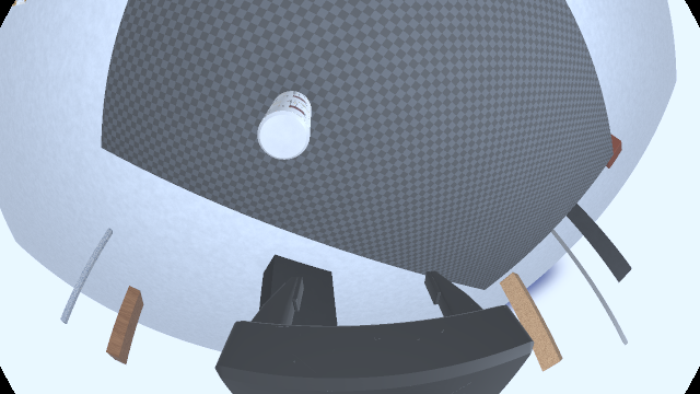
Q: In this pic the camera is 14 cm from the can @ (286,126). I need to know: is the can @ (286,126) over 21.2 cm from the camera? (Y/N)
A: N
